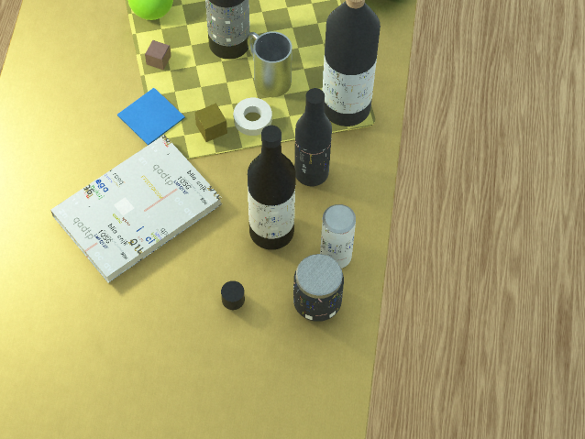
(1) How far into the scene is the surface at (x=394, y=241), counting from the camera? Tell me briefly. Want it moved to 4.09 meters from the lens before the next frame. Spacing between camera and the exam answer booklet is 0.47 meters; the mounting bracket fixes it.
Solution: Around 3.02 meters.
